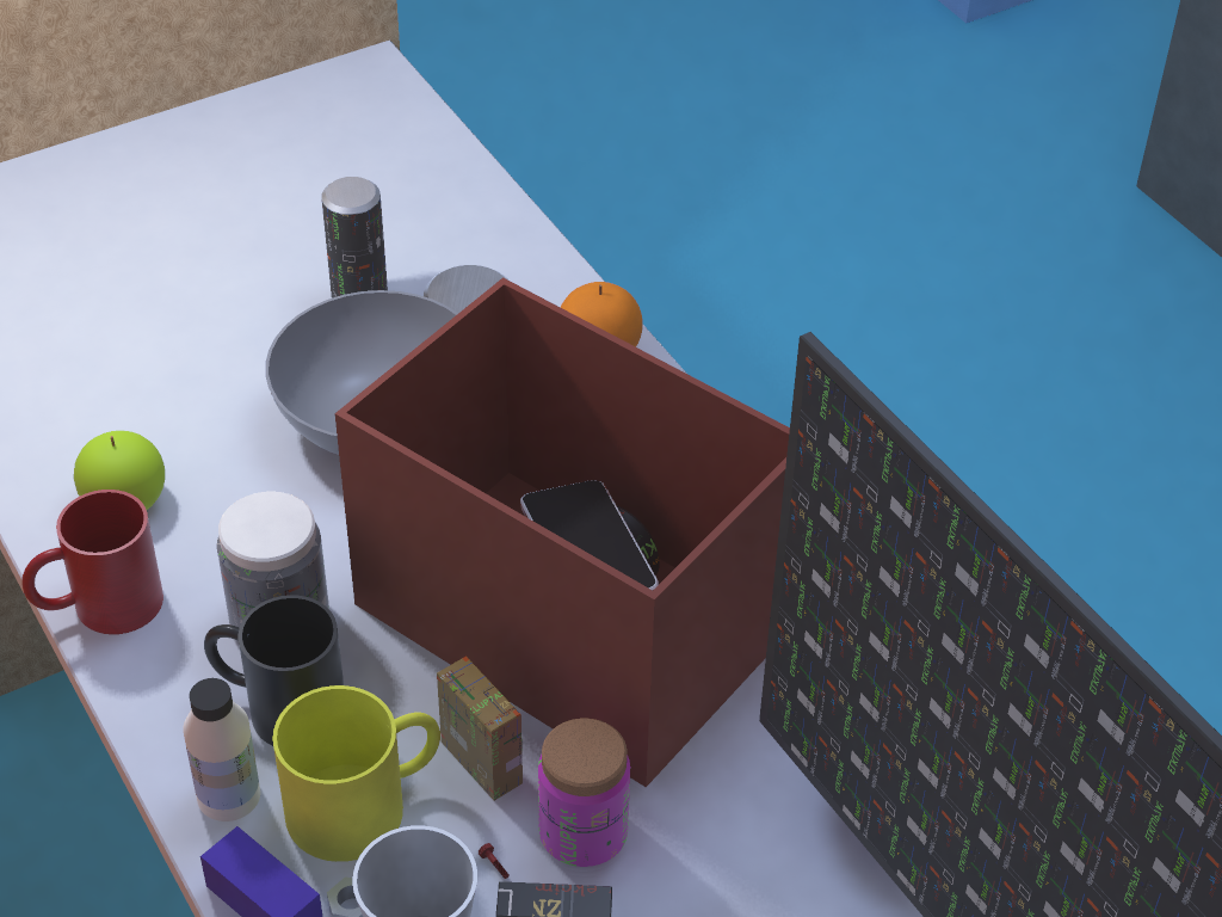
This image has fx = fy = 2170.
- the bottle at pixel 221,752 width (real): 0.05 meters.
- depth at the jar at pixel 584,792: 1.55 meters.
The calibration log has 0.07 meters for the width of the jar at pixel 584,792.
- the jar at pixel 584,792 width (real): 0.07 meters.
